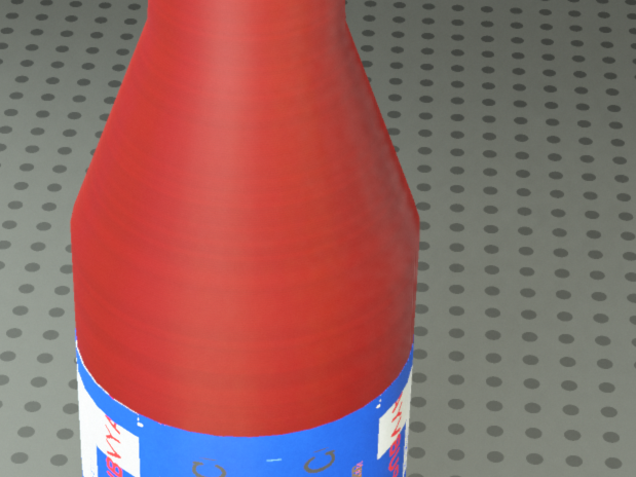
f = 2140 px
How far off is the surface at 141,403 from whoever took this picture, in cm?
36 centimetres
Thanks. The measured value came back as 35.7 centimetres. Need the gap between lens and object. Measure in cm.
35.7 centimetres
